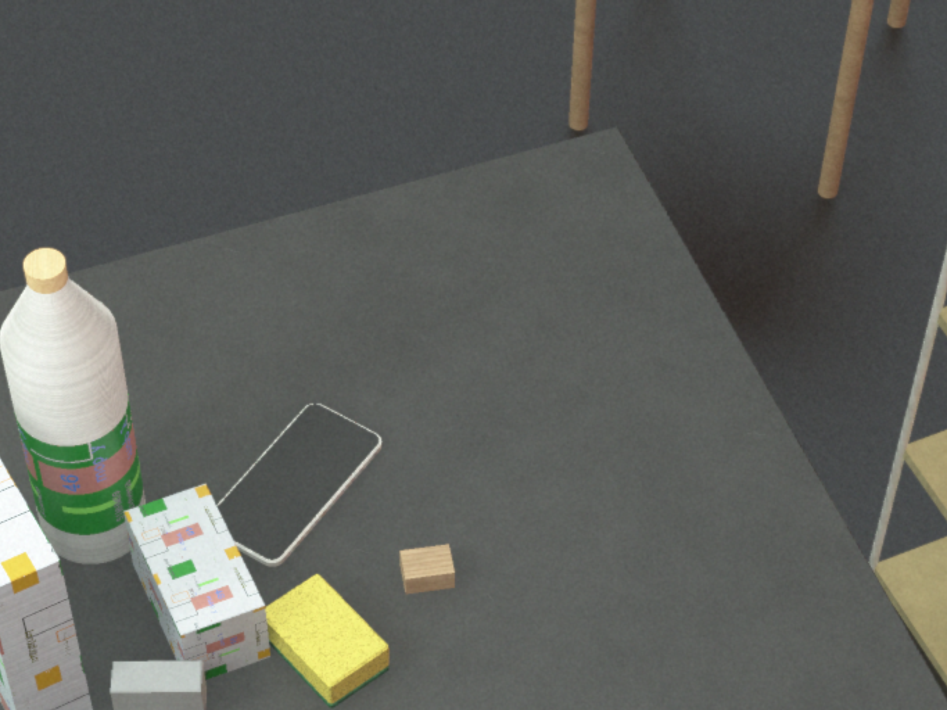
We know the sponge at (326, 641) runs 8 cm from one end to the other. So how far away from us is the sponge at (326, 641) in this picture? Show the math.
Physical span ≈ 8.0 cm (from the question)
Edge pixels: (283, 596), (366, 684)
Span in the image = √((366 - 283)² + (684 - 596)²) = 121 px
Focal length ≈ 2450 px
Depth = focal length · physical span / span in the image = 2450 · 8.0 / 121 = 162.0 cm
